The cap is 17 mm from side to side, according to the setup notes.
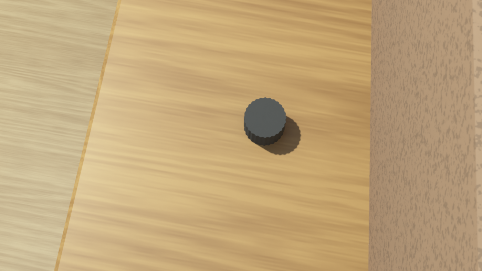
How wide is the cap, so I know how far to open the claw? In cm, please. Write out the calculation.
True size = 1.7 cm (given)
Answer: 1.7 cm
